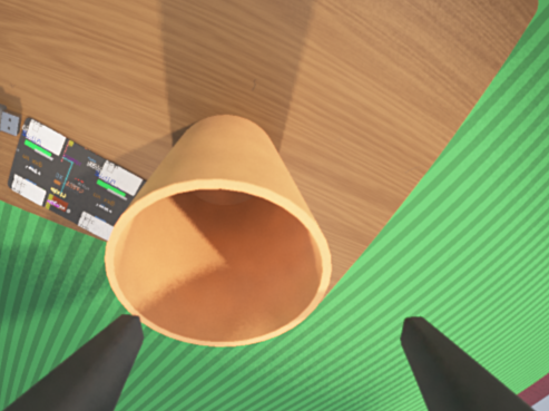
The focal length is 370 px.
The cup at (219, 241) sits 189mm from the camera.
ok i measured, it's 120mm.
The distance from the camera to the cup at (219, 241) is 120mm.
